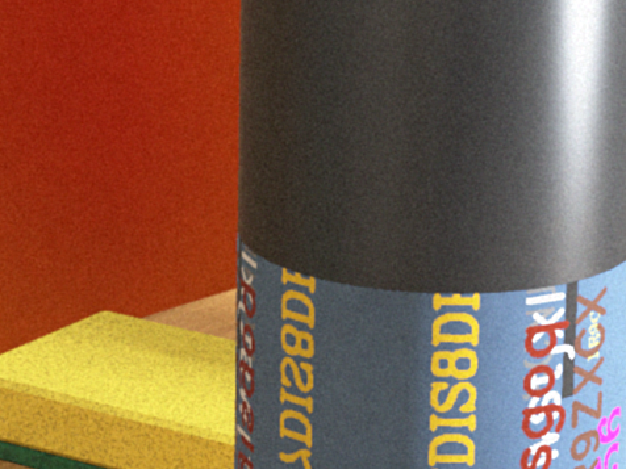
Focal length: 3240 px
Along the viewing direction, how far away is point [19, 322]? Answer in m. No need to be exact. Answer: 2.21 metres
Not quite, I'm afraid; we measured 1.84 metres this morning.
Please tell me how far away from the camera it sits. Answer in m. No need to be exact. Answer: 1.84 metres
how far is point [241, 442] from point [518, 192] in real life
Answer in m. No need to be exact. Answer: 0.08 metres
